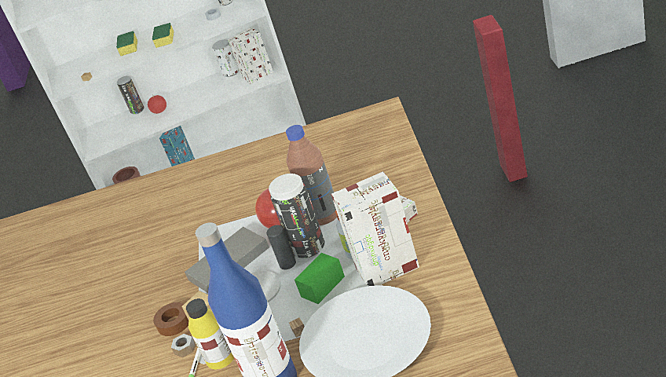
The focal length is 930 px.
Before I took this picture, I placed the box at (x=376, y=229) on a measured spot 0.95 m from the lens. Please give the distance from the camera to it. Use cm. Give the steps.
Depth ≈ 95.0 cm (from the question)
Answer: 95.0 cm
